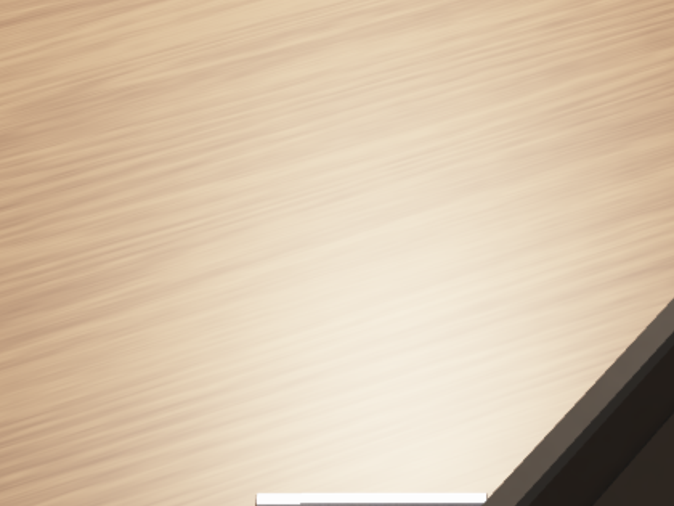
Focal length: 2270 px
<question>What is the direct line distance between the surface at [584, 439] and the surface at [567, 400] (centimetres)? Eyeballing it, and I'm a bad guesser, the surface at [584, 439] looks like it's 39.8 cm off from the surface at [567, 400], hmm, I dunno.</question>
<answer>Approx. 30.2 cm</answer>
